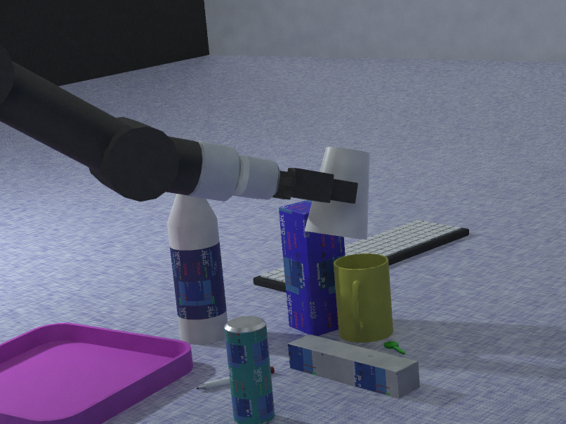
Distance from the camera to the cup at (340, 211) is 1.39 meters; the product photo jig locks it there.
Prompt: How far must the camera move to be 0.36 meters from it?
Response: 1.03 meters

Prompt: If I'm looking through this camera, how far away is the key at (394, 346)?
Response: 1.76 meters

